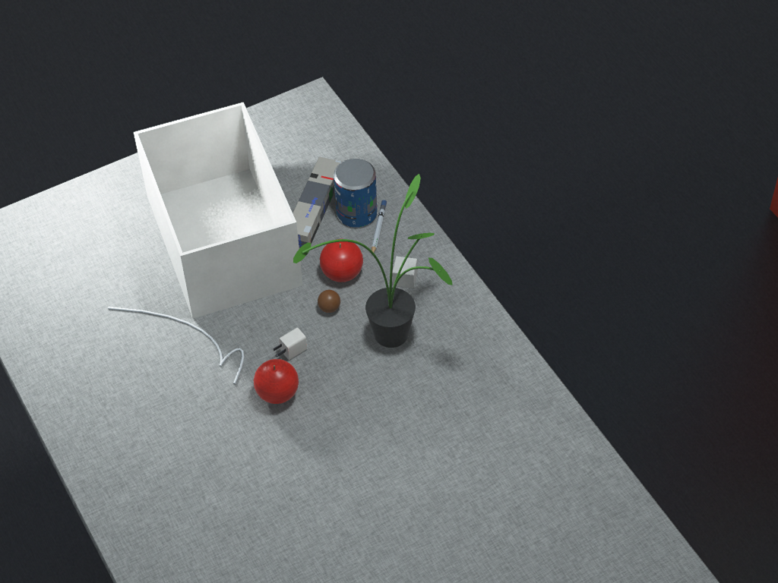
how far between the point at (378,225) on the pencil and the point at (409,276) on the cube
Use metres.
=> 0.15 metres
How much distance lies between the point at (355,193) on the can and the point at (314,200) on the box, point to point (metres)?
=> 0.1 metres
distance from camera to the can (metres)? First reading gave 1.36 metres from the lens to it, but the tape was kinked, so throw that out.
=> 2.76 metres
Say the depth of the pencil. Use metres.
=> 2.82 metres
